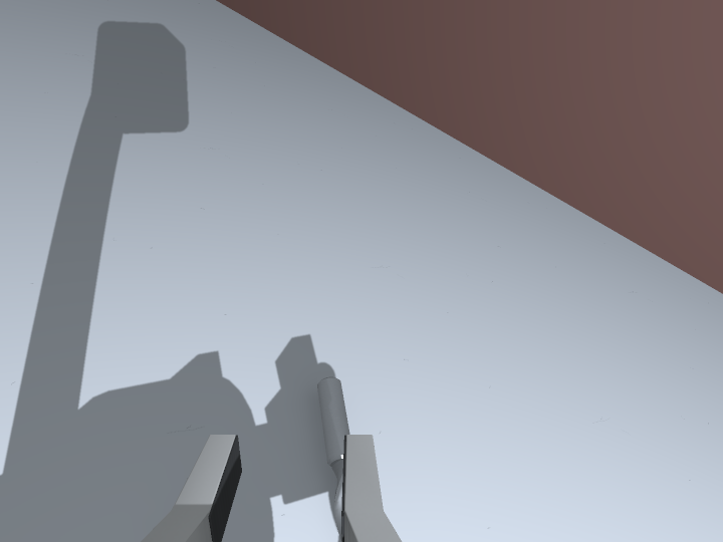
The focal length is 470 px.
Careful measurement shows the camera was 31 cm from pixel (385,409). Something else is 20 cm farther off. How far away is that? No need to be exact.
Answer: Going by the figure you gave, it's 51 cm.
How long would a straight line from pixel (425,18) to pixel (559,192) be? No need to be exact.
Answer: The straight-line distance between pixel (425,18) and pixel (559,192) is 37 cm.
